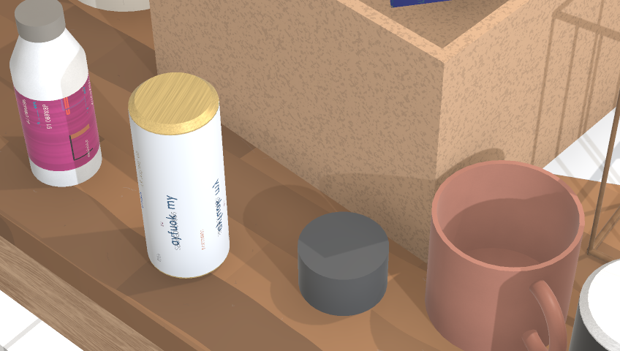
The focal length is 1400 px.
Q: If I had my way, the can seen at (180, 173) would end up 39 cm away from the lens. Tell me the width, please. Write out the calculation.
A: Depth ≈ 84.3 cm
Edges: (137, 178), (223, 172)
Apparent span = √((223 - 137)² + (178 - 172)²) = 86 px
Real span = depth · apparent span / focal length = 84.3 · 86 / 1400 = 5.2 cm
